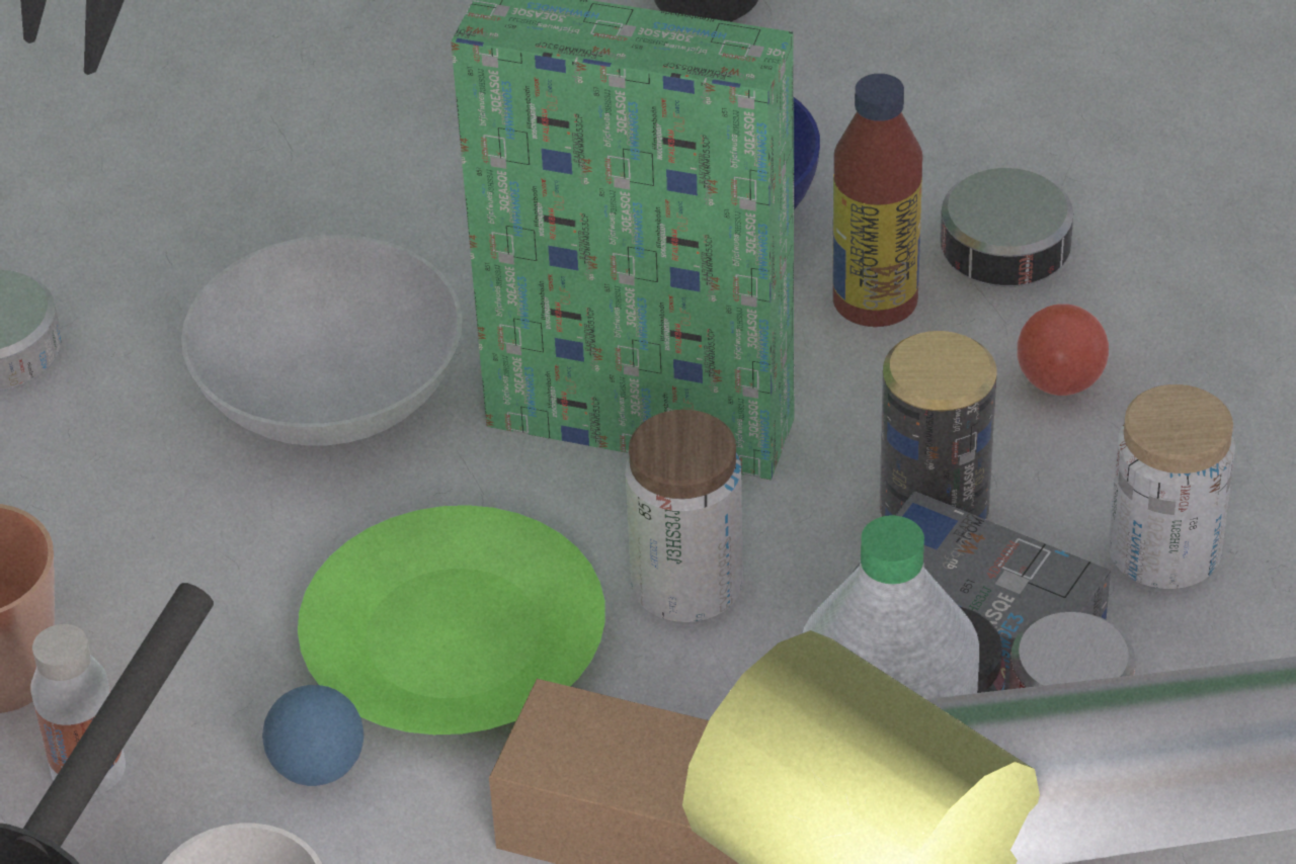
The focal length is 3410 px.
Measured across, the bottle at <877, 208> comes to 0.05 meters.
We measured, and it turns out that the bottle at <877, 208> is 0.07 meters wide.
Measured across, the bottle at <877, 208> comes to 0.07 meters.
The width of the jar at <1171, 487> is 0.08 meters.
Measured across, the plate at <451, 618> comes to 0.23 meters.
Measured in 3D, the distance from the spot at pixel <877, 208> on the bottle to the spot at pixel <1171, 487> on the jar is 0.37 meters.
